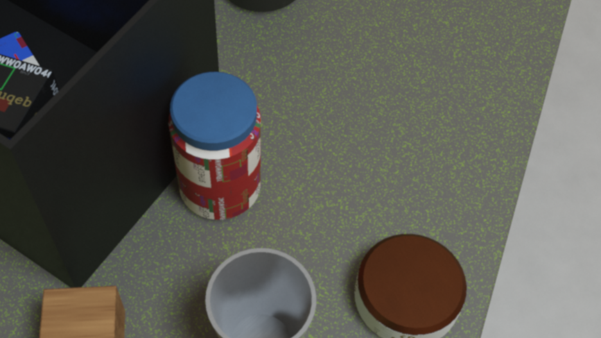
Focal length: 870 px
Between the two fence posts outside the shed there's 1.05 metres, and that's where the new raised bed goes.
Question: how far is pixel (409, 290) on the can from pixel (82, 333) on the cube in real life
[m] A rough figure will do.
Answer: It's about 0.25 metres.

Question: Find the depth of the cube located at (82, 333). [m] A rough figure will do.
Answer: Close to 0.63 metres.

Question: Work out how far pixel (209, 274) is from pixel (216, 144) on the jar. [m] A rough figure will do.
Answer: Around 0.13 metres, point to point.

